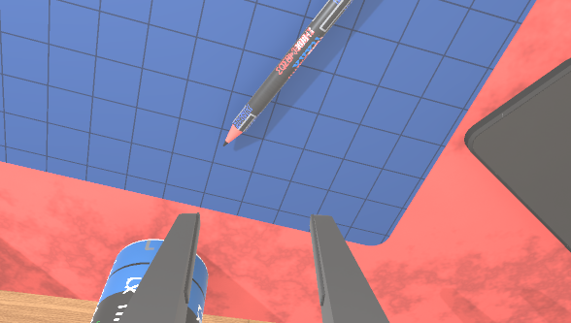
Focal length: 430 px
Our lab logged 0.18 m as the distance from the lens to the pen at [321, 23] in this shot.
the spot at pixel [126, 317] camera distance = 0.099 m
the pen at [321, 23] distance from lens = 0.18 m
